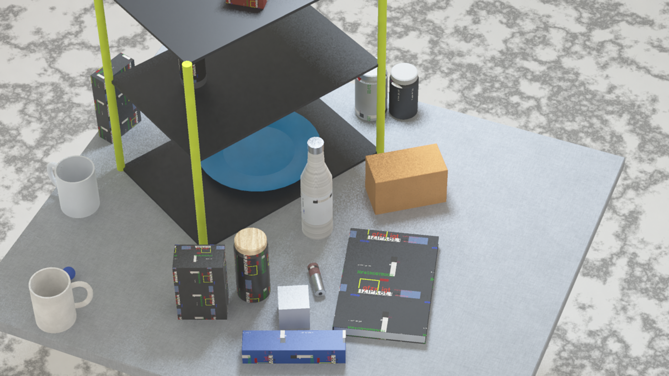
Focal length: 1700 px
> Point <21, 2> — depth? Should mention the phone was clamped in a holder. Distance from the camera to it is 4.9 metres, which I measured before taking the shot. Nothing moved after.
4.9 metres
